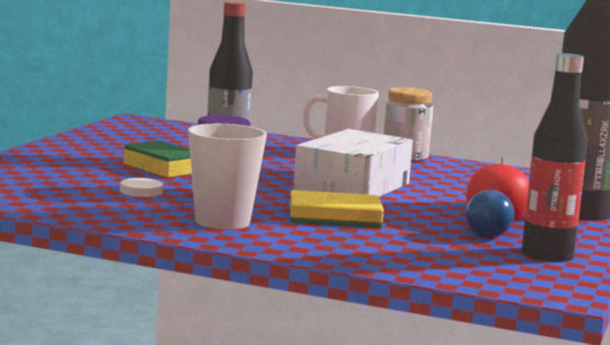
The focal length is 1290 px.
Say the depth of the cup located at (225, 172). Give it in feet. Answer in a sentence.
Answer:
The camera is 4.8 feet from the cup located at (225, 172).
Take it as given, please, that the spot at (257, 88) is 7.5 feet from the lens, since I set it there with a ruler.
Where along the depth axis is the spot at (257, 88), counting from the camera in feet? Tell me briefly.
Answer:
7.5 feet, going by the figure you gave.
